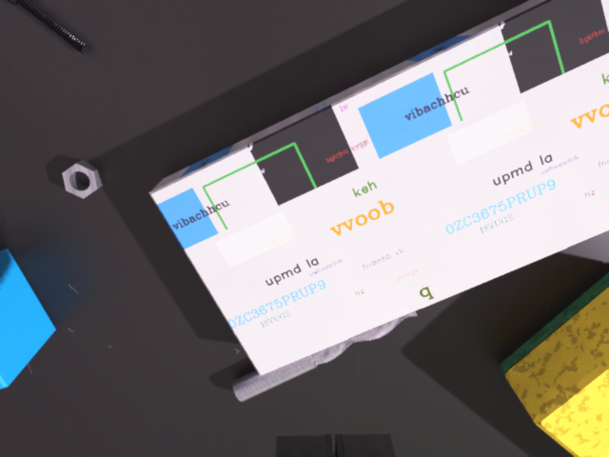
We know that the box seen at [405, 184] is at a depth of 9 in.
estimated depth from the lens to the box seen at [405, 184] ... 9 in
